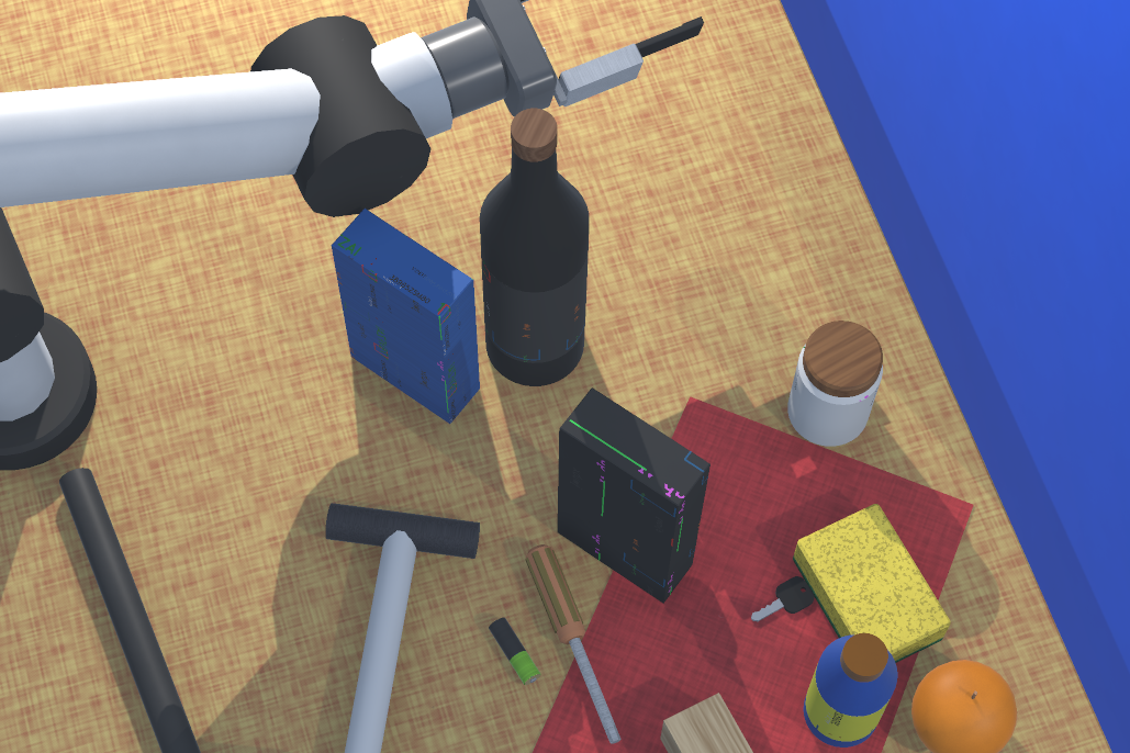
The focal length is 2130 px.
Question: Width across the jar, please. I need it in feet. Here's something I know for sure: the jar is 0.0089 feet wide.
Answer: I think there's been a mix-up: it looks like 0.2 feet, not 0.0089 feet.

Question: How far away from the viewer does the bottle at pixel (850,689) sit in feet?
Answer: 4.6 feet

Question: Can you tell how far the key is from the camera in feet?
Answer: 5.1 feet

